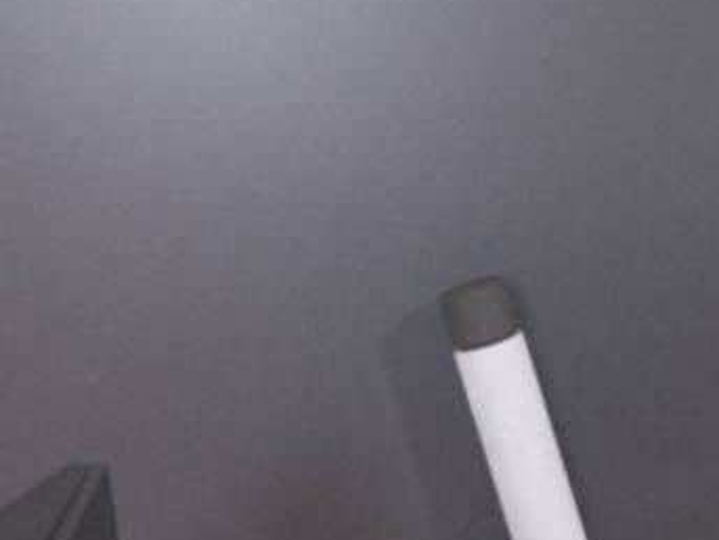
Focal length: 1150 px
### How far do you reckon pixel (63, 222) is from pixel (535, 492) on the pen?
8.4 cm

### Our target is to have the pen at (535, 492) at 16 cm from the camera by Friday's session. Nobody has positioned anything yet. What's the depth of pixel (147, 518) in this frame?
18.9 cm

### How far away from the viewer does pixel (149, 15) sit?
17.9 cm

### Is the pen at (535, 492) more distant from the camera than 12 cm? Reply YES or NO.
YES

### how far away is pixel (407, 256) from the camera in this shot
18 cm

